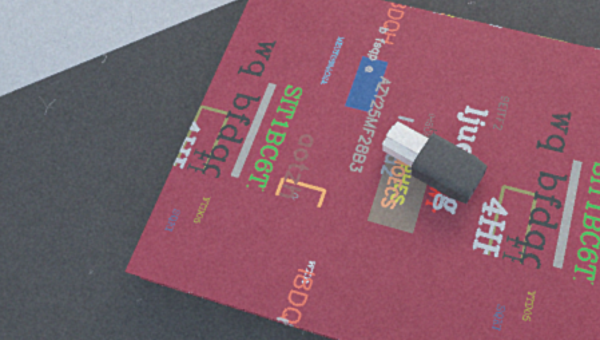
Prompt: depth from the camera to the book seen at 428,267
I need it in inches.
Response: 8.7

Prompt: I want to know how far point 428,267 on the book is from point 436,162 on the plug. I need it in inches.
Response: 1.6

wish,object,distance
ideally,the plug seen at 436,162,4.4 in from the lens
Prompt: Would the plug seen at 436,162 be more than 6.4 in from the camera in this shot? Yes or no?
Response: yes

